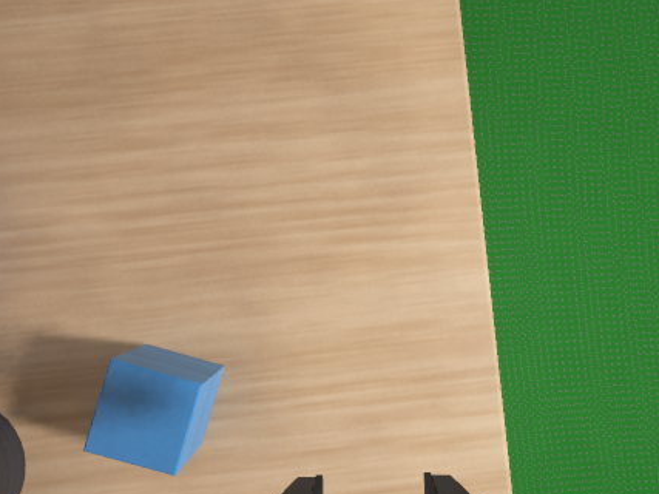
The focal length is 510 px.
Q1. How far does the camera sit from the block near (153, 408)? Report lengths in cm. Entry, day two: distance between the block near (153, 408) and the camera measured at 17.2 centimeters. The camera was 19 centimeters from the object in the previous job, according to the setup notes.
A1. 17.2 cm

